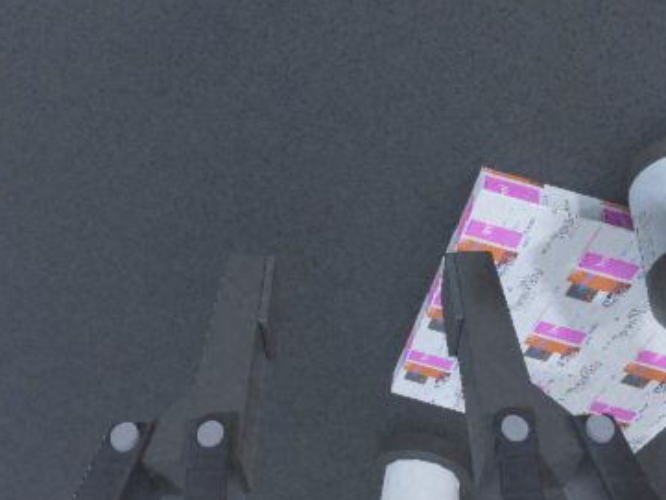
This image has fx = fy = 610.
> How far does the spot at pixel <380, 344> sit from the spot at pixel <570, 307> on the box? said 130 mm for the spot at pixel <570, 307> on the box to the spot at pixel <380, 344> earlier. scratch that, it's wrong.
It's about 154 mm.
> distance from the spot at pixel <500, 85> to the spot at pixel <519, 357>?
They're about 203 mm apart.
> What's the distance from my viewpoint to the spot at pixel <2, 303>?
Roughly 550 mm from the viewpoint.
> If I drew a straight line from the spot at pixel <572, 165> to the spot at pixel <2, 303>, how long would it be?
It's about 485 mm.
